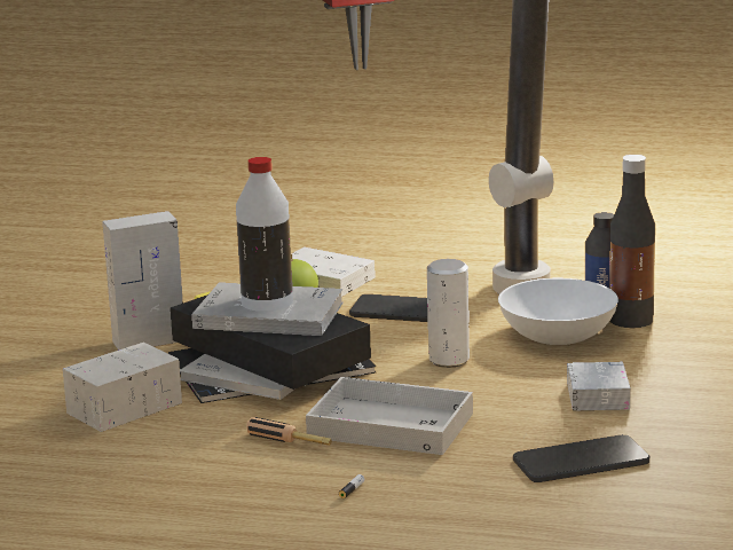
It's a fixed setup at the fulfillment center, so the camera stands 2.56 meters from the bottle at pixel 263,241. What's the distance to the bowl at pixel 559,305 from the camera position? 2.79 meters.
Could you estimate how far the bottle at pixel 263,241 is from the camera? 2.56 meters.
